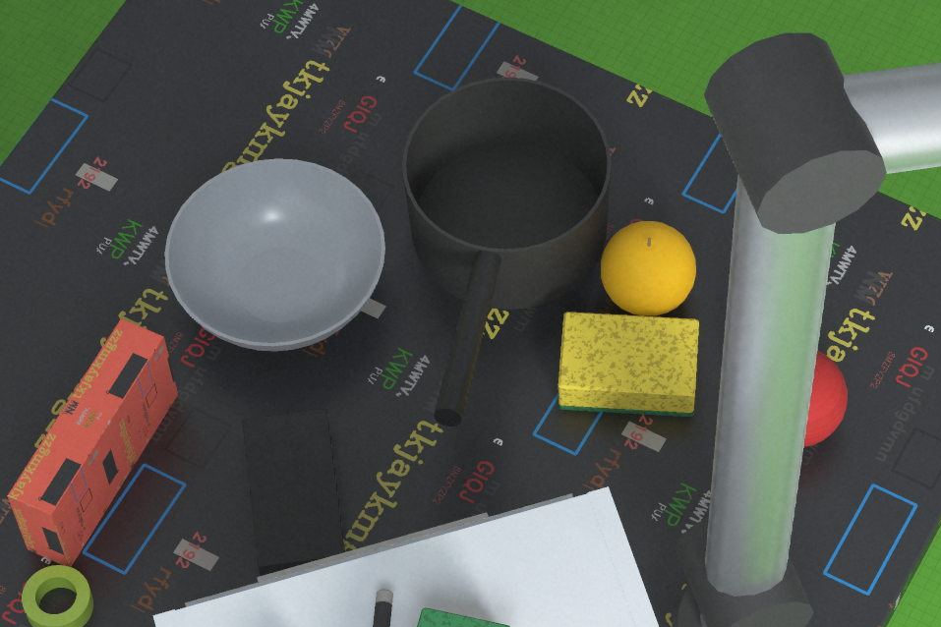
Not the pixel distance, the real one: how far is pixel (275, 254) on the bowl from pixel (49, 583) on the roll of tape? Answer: 0.35 m
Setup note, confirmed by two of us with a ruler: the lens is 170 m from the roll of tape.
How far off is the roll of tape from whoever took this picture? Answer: I think there's been a mix-up: it looks like 2.33 m, not 170 m.
